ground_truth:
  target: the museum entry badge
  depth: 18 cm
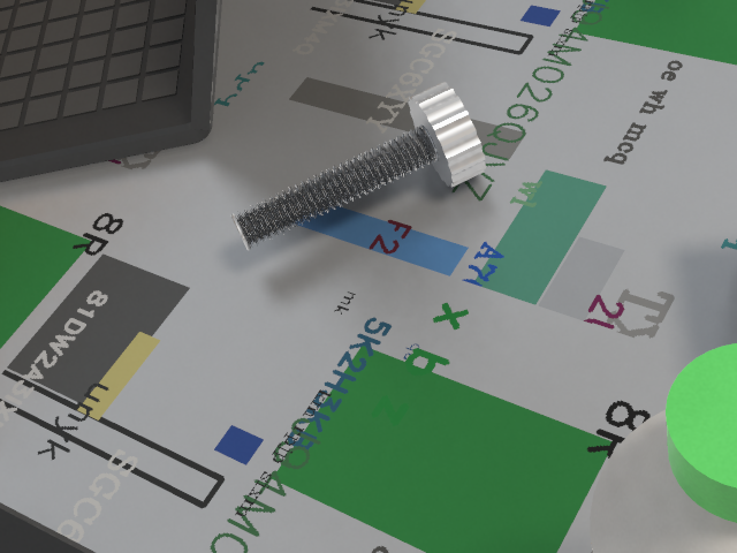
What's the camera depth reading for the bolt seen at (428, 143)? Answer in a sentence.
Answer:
I'd estimate 43.1 cm.
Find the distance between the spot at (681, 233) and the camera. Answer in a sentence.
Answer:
It's roughly 40.7 cm from the lens.
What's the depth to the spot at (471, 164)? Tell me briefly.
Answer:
Looks like 42.6 cm.
